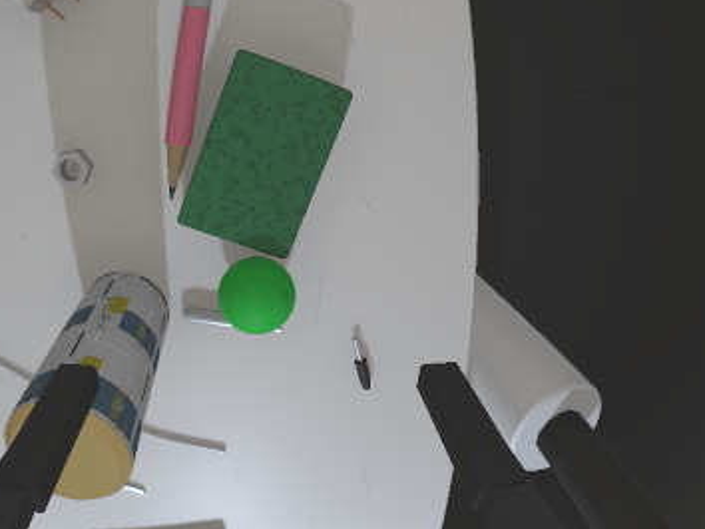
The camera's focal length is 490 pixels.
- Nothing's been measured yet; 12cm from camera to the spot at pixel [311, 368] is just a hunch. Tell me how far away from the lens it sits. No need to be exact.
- Close to 32cm.
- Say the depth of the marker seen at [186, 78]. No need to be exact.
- I'd say 22cm.
